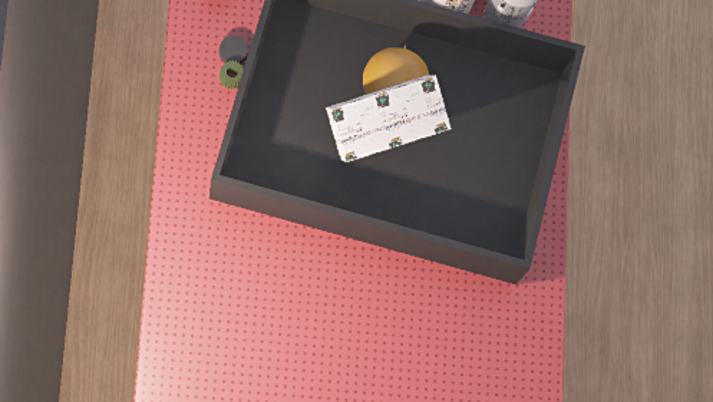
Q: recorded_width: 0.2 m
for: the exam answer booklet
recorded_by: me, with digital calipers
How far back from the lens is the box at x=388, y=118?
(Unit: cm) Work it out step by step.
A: Physical size ~ 6.8 cm
Edges: (380, 91), (397, 146)
Apparent size = sqrt((397 - 380)**2 + (146 - 91)**2) = 58 px
Focal length ~ 1480 px
Distance from the camera = focal length * physical size / apparent size = 1480 * 6.8 / 58 = 173.5 cm
